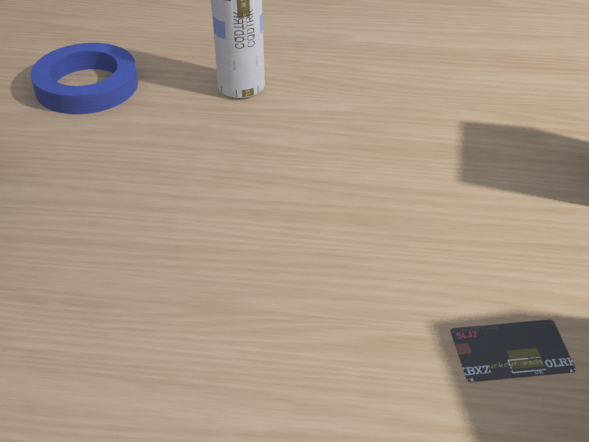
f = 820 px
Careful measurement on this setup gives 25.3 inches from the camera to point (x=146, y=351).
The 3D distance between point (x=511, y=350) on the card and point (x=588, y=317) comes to 3.1 inches.
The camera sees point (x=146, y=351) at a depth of 25.3 inches.
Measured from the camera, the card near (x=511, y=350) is 25.1 inches away.
